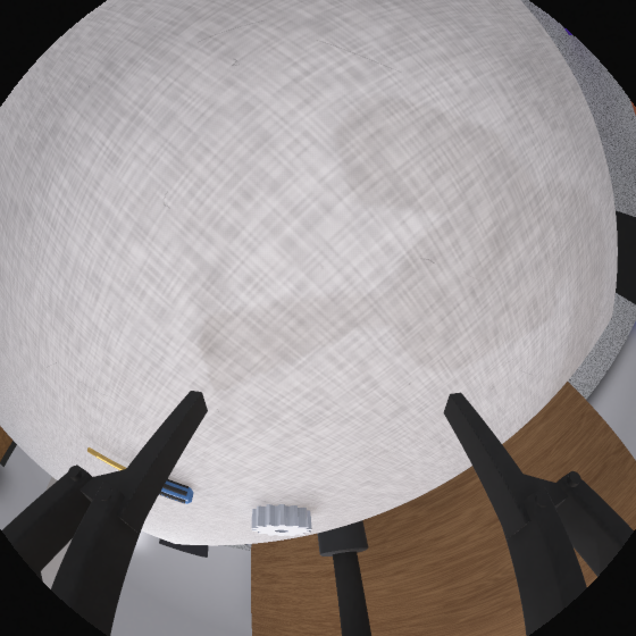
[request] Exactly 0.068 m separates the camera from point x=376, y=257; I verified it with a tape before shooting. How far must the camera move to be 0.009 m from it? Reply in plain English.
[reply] That would be 0.059 m.
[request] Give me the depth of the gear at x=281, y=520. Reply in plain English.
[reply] 0.134 m.
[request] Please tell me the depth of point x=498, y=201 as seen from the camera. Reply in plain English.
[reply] 0.061 m from the camera.
